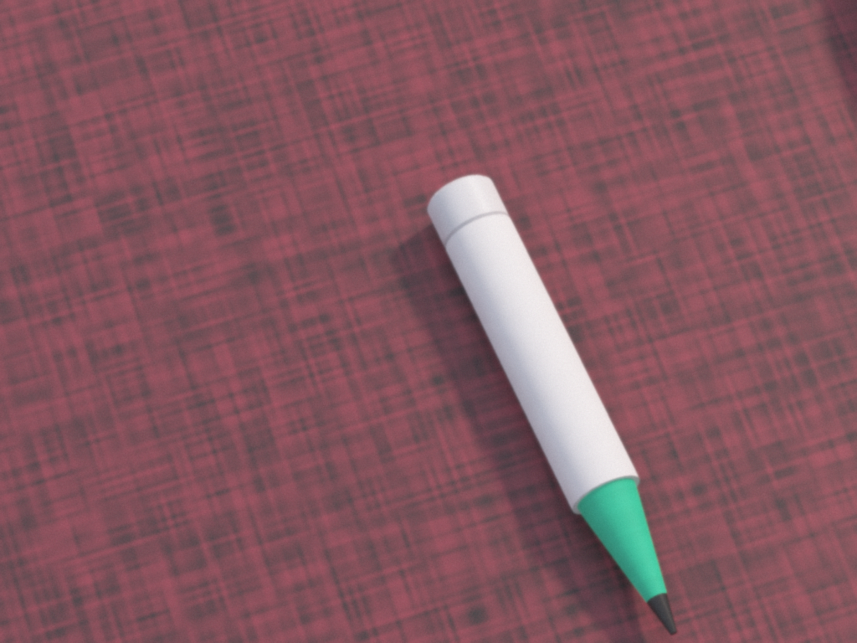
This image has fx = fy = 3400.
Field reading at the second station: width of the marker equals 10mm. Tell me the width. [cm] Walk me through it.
Actual span ≈ 1.0 cm (from the question)
Answer: 1.0 cm
